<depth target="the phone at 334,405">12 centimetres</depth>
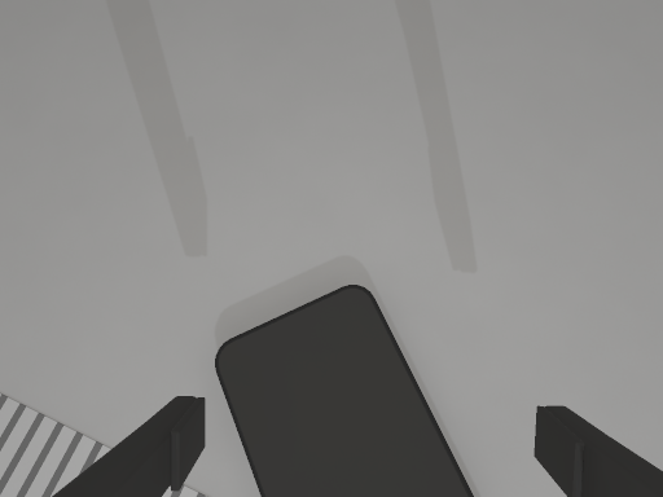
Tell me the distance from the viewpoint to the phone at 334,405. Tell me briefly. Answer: The distance between the lens and the phone at 334,405 is 12 centimetres.
